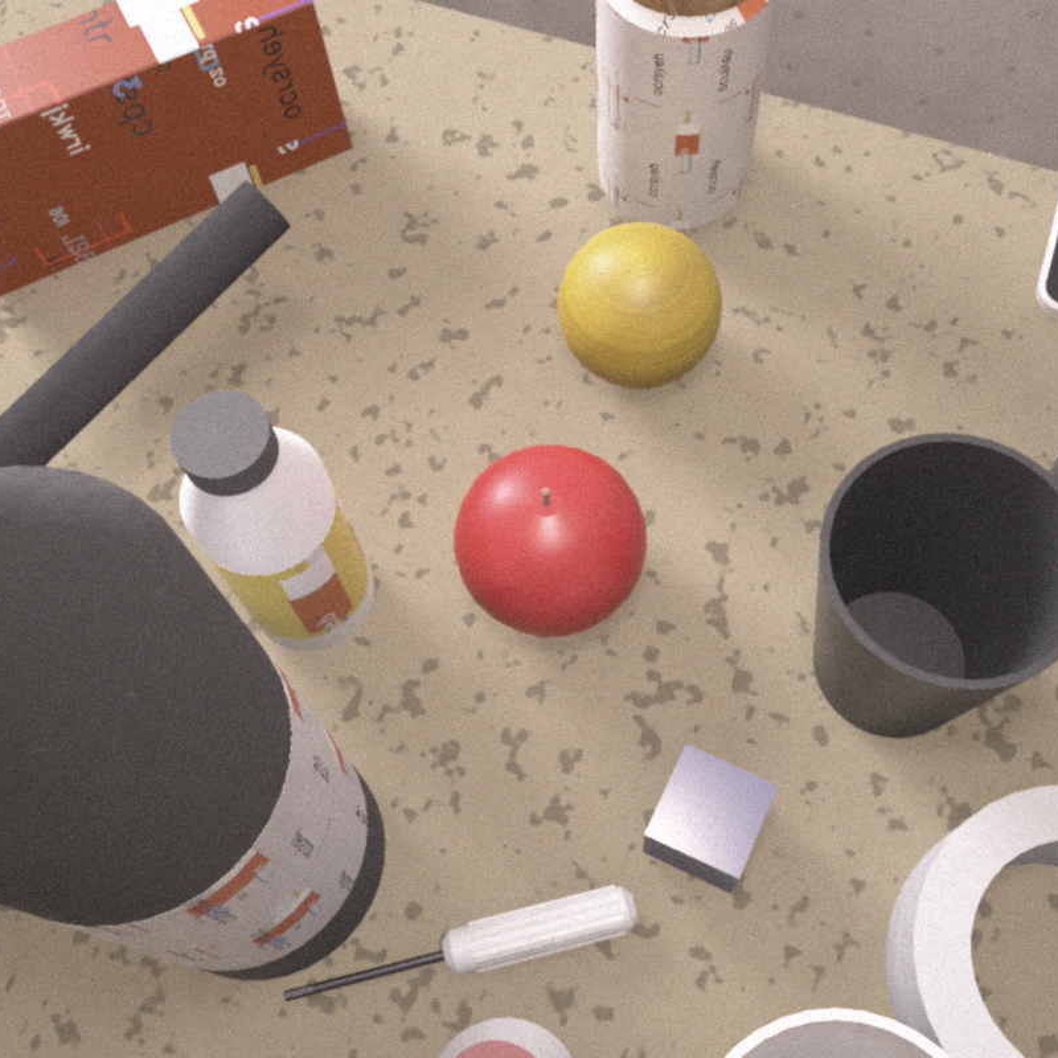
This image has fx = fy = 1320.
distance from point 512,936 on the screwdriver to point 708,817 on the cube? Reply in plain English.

The 3D distance between point 512,936 on the screwdriver and point 708,817 on the cube comes to 79 mm.

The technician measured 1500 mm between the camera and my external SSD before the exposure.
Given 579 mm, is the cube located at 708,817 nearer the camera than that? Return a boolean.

true

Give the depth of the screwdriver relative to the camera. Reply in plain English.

The depth at the screwdriver is 456 mm.

